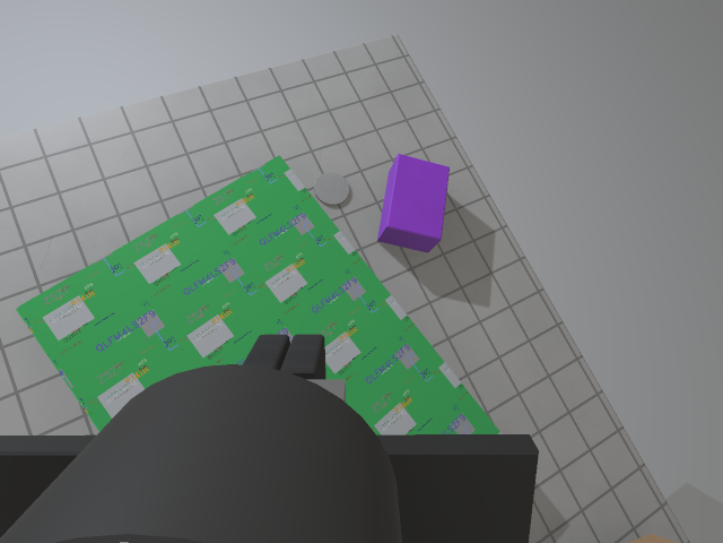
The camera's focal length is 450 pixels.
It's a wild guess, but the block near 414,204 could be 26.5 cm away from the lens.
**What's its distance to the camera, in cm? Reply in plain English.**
28.6 cm from the camera.

